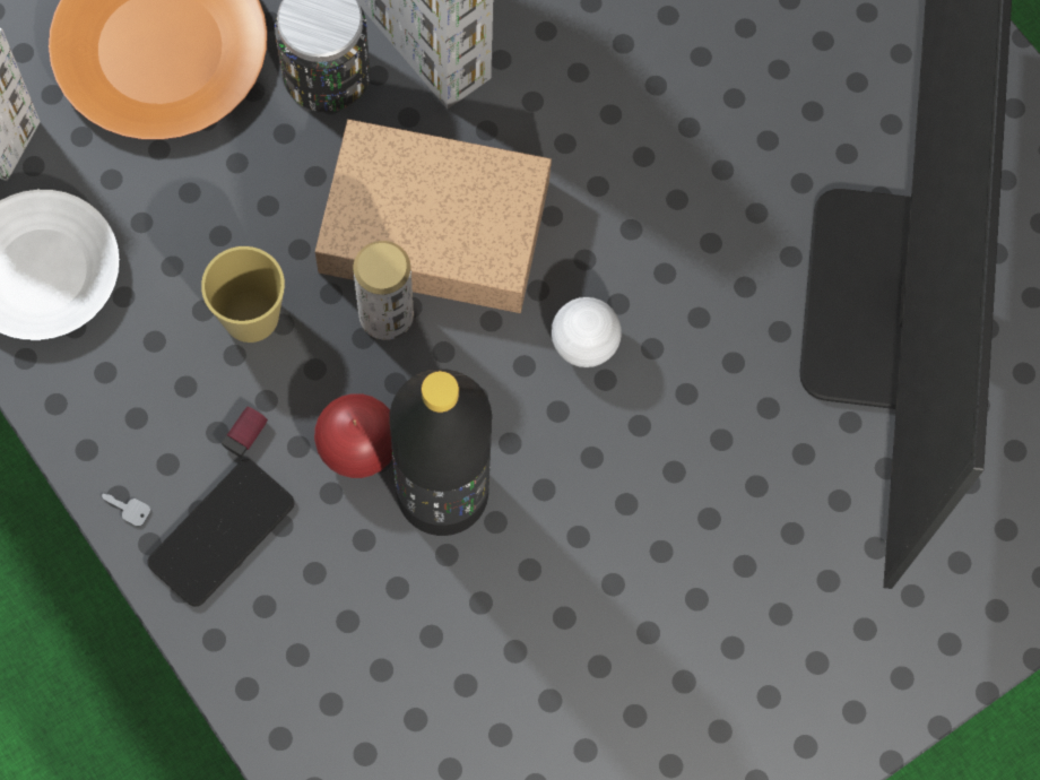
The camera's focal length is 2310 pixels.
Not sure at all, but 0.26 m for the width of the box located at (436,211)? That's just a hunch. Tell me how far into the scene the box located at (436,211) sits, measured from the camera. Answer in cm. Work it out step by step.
True span: about 20.3 cm
Endpoints: (330, 194), (536, 236)
Apparent span = sqrt((536 - 330)^2 + (236 - 194)^2) = 210 px
Depth = focal length * true span / apparent span = 2310 * 20.3 / 210 = 223.3 cm
